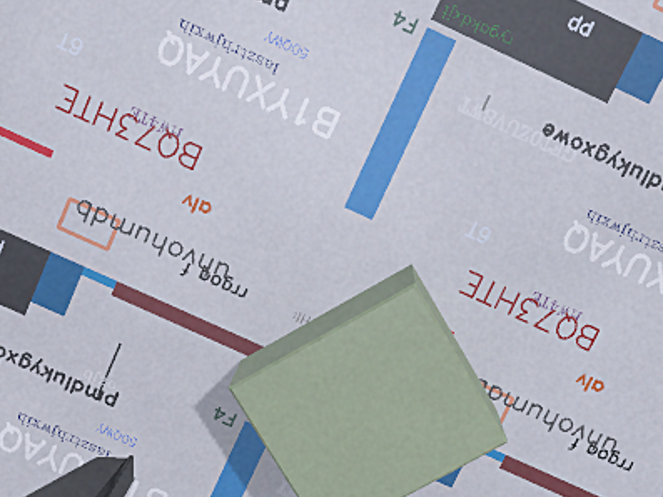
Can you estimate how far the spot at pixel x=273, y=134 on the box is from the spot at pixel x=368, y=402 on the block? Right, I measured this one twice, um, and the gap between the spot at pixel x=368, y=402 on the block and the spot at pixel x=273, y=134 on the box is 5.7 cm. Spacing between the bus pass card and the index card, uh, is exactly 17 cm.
5.7 cm
